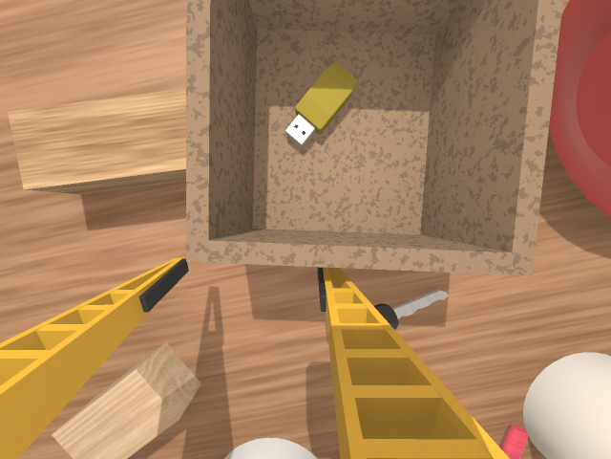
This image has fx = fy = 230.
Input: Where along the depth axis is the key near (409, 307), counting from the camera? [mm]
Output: 137
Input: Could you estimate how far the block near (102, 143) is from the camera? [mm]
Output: 106
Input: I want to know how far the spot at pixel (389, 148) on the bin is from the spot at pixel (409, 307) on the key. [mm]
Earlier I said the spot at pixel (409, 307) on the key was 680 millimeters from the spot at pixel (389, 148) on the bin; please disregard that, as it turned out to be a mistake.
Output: 95
